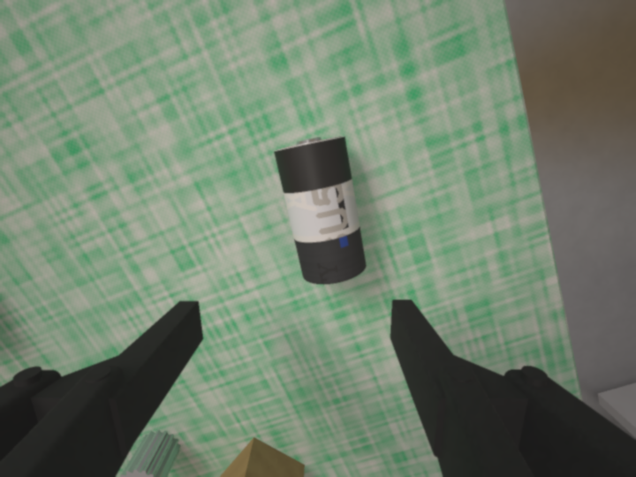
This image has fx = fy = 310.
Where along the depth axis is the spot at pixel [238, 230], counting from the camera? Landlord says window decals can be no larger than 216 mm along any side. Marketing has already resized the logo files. 133 mm
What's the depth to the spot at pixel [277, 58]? 114 mm
